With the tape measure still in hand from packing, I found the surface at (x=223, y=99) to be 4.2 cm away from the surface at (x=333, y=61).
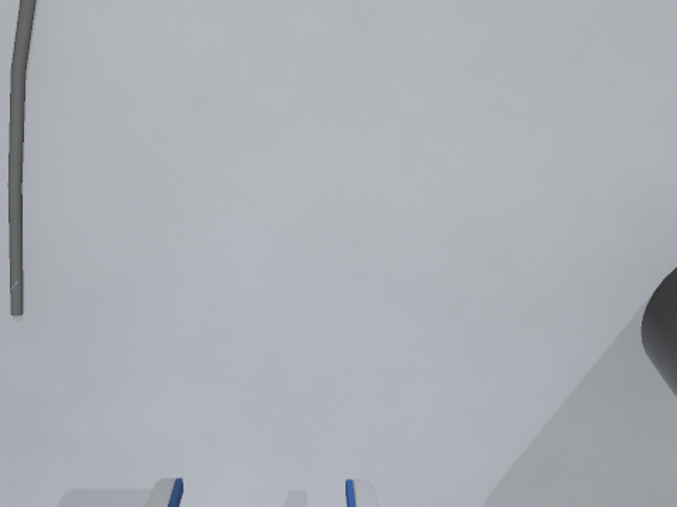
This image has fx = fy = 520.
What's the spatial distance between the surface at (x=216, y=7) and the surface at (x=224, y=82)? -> Approximately 2.4 cm.
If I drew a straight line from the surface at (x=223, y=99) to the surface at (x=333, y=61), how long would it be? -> 4.2 cm.
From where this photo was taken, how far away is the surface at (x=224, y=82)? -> Approximately 18.4 cm.
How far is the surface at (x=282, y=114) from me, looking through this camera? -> Approximately 19 cm.
